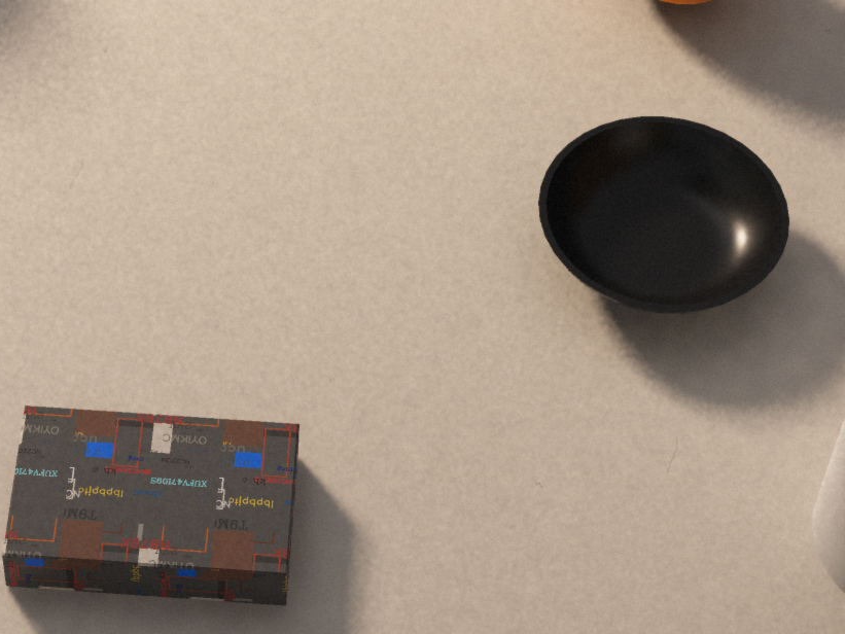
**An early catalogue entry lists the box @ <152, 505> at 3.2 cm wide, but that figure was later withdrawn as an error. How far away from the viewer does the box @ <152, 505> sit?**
I'd say 93.4 cm.

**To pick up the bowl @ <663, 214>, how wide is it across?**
roughly 9.4 cm

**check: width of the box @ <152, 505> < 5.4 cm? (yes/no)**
No

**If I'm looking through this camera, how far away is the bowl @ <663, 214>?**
The bowl @ <663, 214> sits about 103 cm away.

